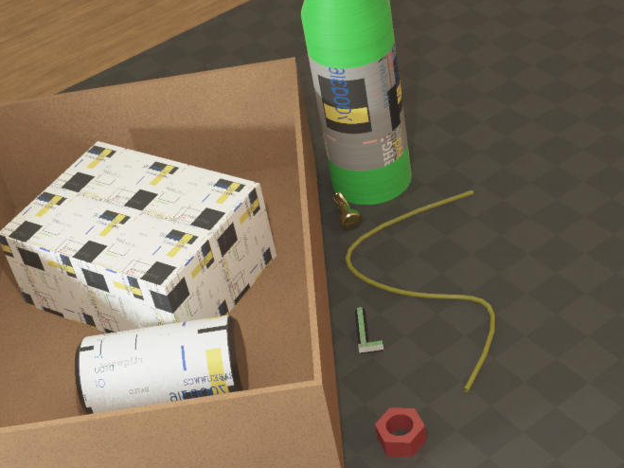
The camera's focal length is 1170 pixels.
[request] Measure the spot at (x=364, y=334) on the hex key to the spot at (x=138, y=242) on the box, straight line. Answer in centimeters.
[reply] Close to 19.7 centimetres.
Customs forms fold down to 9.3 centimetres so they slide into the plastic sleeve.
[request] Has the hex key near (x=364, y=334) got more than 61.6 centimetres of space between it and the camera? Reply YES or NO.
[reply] YES
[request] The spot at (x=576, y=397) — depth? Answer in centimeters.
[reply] 87 centimetres from the camera.
